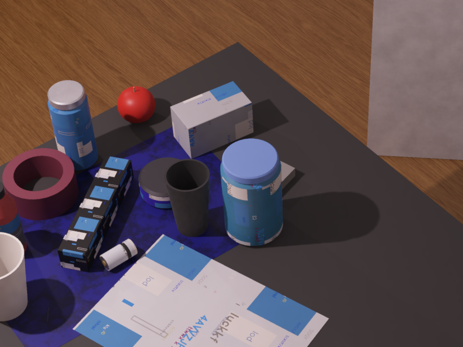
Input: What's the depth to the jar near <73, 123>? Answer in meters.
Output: 1.81 m
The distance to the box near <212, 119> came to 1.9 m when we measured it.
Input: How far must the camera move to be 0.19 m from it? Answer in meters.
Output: 1.71 m
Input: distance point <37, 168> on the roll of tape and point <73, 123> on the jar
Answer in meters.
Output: 0.11 m
